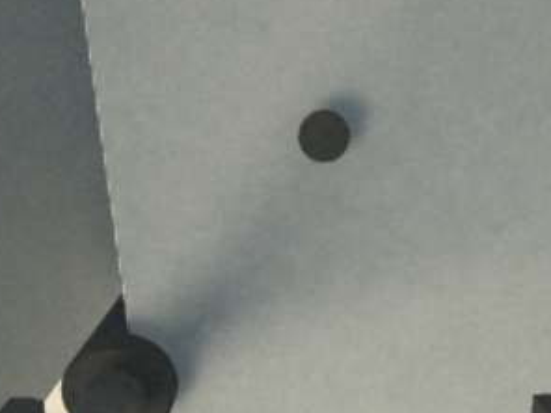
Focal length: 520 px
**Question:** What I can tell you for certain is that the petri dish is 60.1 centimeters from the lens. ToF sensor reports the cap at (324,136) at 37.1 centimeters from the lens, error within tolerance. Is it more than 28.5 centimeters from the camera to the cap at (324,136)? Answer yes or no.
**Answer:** yes

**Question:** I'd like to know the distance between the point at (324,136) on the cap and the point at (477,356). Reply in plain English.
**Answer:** As the crow flies, the point at (324,136) on the cap to the point at (477,356) is 22.3 centimeters.

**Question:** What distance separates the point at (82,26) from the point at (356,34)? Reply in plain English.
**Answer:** A string stretched from the point at (82,26) to the point at (356,34) would measure 99.9 centimeters.

